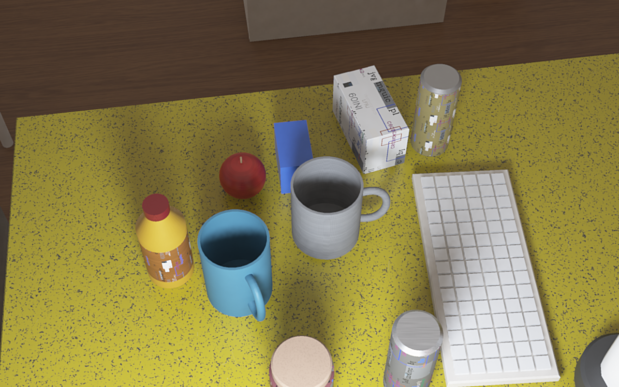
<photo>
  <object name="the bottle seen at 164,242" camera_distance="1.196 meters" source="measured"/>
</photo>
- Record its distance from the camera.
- 1.196 meters.
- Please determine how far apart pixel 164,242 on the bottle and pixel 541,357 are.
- Approximately 0.556 meters.
